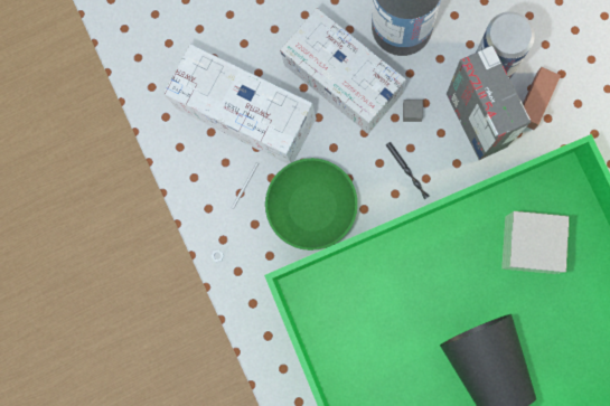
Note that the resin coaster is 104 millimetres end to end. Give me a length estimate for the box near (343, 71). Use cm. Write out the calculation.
Depth ≈ 107.4 cm
Endpoints: (296, 32), (388, 107)
Span in pixels = sqrt((388 - 296)^2 + (107 - 32)^2) = 119 px
Focal length ≈ 930 px
Actual span = depth * span in pixels / focal length = 107.4 * 119 / 930 = 13.7 cm
